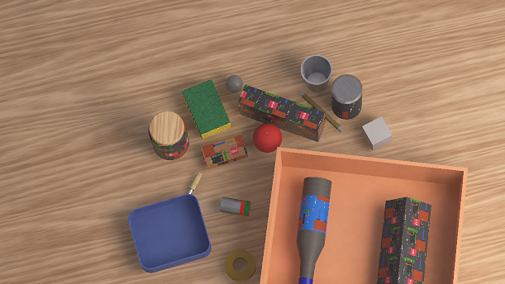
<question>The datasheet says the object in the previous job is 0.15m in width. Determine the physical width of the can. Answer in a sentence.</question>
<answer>Measured across, the can comes to 0.06m.</answer>
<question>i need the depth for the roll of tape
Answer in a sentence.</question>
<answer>The camera is separated from the roll of tape by 4.01m.</answer>
